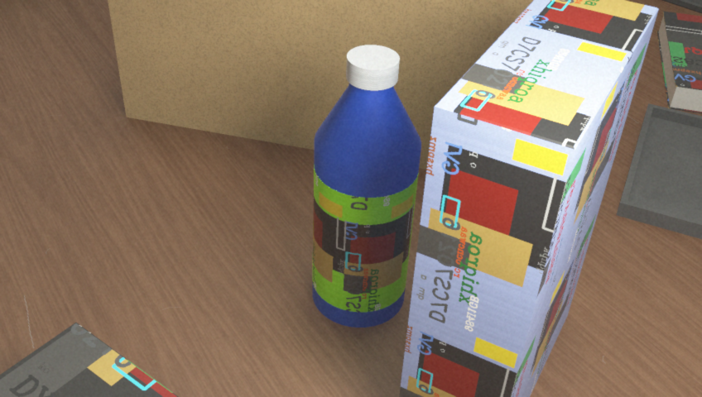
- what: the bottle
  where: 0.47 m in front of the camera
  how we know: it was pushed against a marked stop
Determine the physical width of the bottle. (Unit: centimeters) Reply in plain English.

Measured across, the bottle comes to 6.3 cm.

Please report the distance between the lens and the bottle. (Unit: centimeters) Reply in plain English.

Seen from the camera, the bottle lies at a depth of 47 cm.

